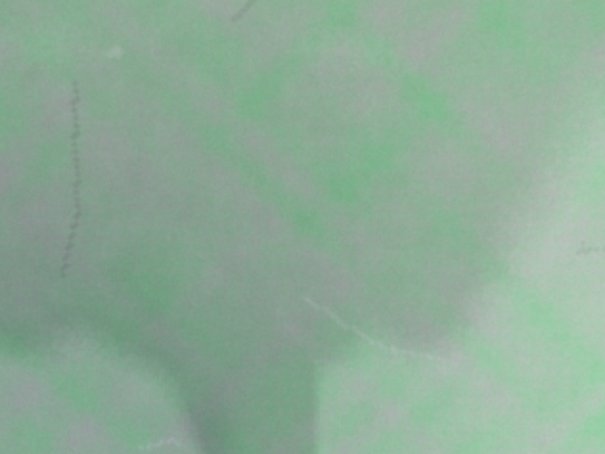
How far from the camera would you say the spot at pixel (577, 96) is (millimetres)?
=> 93 mm.
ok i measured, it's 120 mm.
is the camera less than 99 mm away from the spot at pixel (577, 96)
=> No.
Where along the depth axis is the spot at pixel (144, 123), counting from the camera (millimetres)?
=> 125 mm.
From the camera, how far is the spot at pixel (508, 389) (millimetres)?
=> 138 mm.
